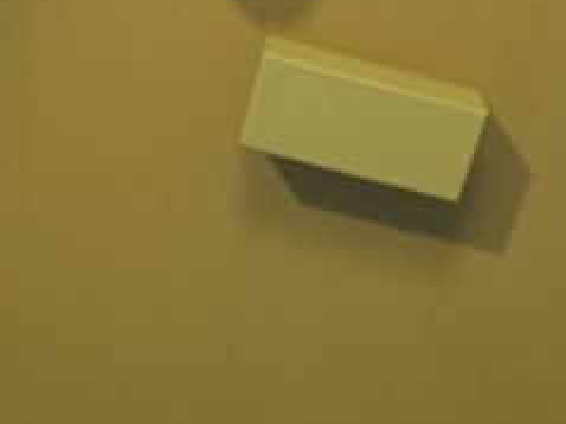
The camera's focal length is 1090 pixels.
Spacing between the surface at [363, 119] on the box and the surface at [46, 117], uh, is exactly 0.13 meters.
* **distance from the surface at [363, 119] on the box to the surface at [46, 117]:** 0.13 meters
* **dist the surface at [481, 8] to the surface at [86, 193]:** 0.18 meters
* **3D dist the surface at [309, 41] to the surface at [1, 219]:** 0.15 meters
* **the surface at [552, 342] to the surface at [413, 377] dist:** 0.06 meters
